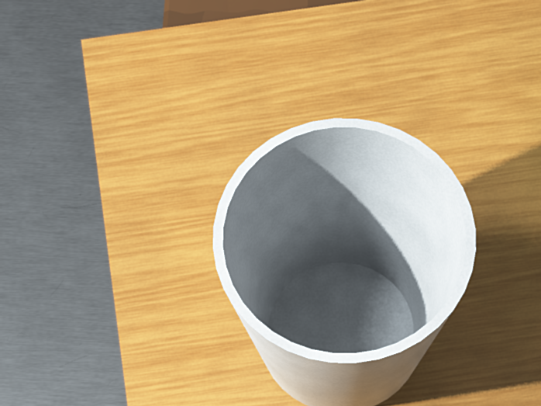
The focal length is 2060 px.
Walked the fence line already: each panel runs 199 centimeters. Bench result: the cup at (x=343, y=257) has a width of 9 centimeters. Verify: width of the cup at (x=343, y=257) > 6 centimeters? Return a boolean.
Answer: true
